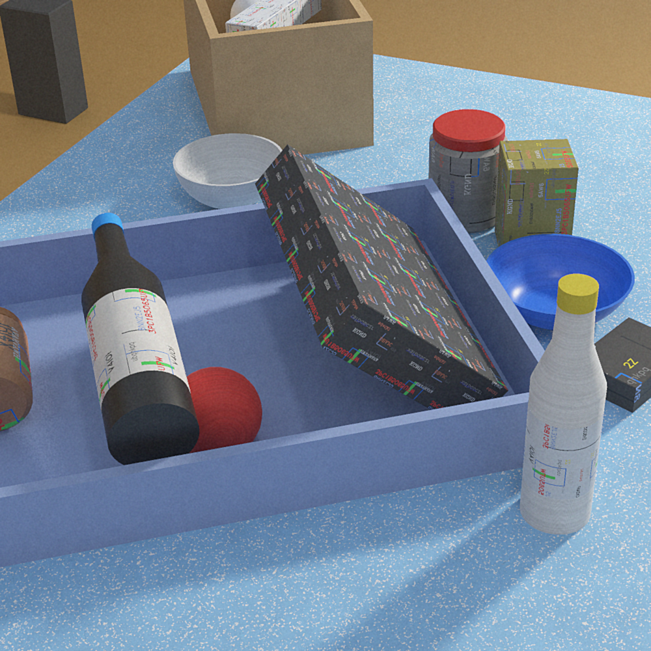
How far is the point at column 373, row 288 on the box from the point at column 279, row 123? Roughly 54.2 centimeters.
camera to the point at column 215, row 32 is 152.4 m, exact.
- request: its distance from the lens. About 152.4 centimeters, going by the photo. Is 152.4 m a typo?
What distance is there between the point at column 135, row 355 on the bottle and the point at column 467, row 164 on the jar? Roughly 50.6 centimeters.
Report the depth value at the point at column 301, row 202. Roughly 121.3 centimeters.
